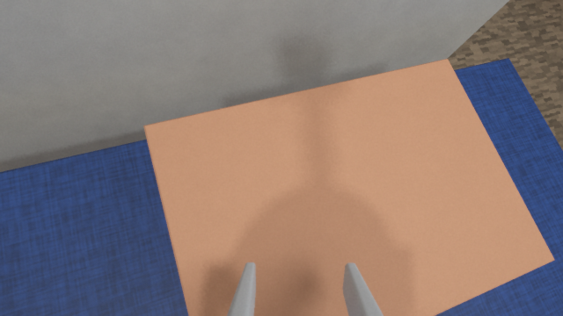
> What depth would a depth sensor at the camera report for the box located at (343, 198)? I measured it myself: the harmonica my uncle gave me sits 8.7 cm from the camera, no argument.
16.5 cm
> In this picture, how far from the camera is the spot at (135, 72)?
25.8 cm
